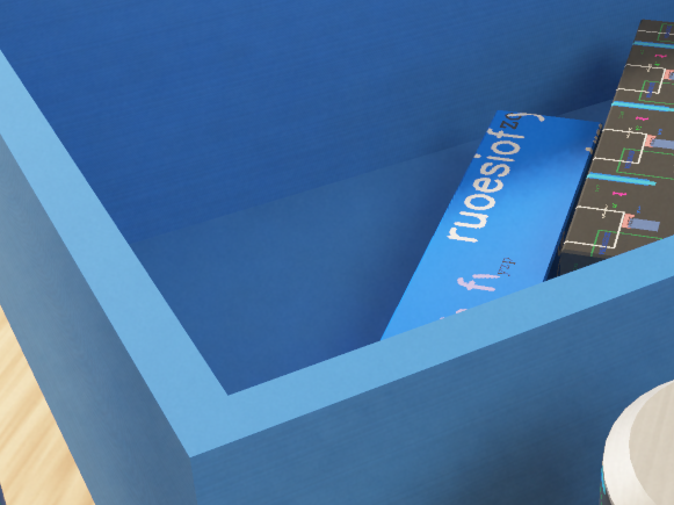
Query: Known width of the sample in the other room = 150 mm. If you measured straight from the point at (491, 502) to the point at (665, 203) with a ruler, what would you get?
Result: 160 mm.
